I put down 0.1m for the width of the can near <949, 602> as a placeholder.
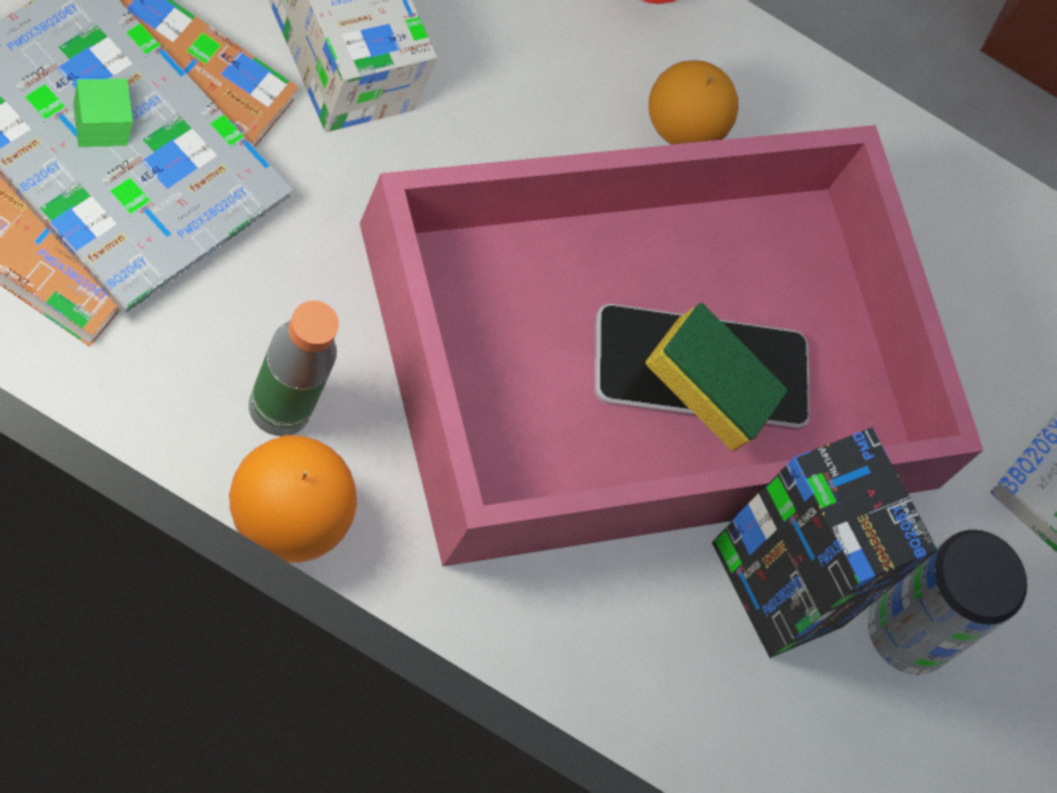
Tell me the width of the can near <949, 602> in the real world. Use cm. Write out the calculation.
Depth ≈ 153.5 cm
Edge pixels: (919, 566), (976, 641)
Apparent span = √((976 - 919)² + (641 - 566)²) = 94 px
Focal length ≈ 2320 px
Physical span = depth × apparent span / focal length = 153.5 × 94 / 2320 = 6.2 cm
